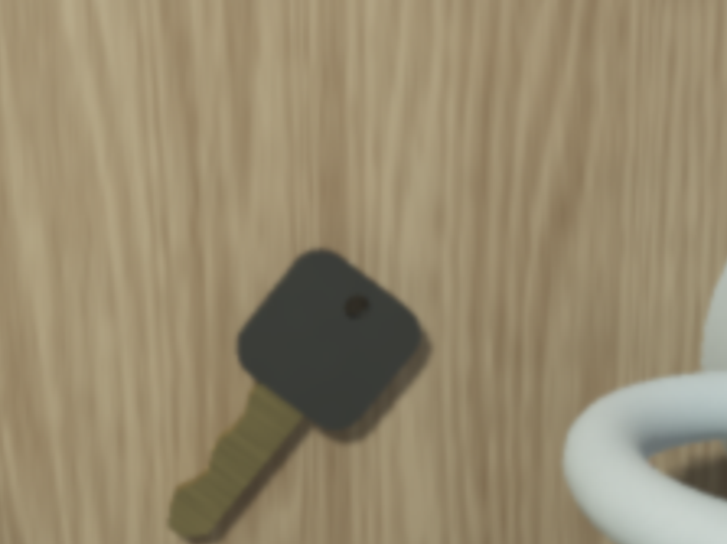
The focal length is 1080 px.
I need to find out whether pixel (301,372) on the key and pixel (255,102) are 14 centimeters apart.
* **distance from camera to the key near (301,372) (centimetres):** 17.4
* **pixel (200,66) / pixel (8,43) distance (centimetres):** 3
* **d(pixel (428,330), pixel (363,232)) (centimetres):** 2
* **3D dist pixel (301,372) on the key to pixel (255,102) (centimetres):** 4.4
